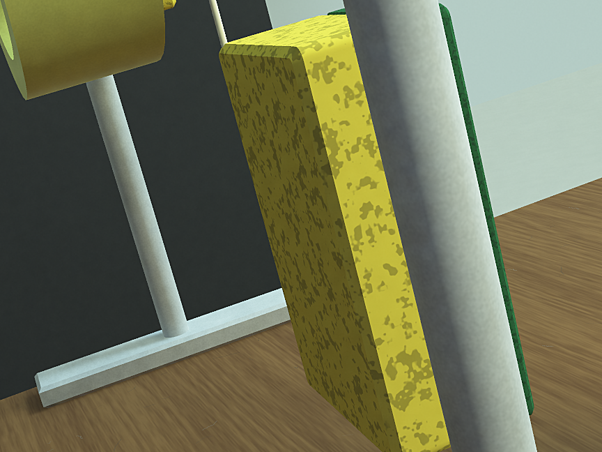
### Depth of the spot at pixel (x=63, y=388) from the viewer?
About 569 mm

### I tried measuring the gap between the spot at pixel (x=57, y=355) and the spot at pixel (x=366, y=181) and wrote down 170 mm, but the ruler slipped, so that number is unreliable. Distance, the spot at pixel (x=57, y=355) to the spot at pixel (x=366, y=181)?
About 1198 mm

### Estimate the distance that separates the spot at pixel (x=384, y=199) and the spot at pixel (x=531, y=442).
About 70 mm

